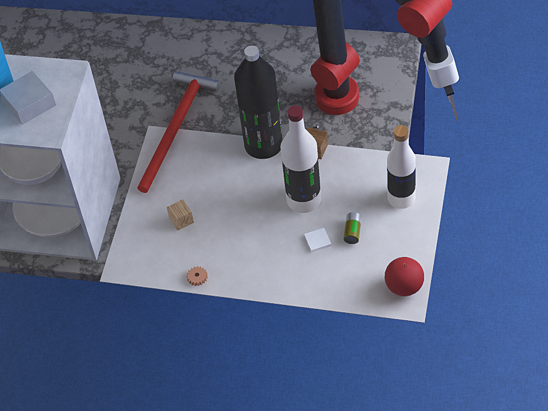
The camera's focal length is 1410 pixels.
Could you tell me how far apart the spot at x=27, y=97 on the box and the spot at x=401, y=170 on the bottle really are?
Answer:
Roughly 78 centimetres in a straight line.
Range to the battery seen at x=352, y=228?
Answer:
It's roughly 299 centimetres from the lens.
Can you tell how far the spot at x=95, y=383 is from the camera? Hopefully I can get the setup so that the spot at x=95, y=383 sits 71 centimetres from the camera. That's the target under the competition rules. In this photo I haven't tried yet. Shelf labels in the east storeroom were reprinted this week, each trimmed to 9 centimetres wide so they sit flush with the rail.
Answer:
385 centimetres or so.
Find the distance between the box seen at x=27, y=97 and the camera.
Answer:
About 275 centimetres from the camera.
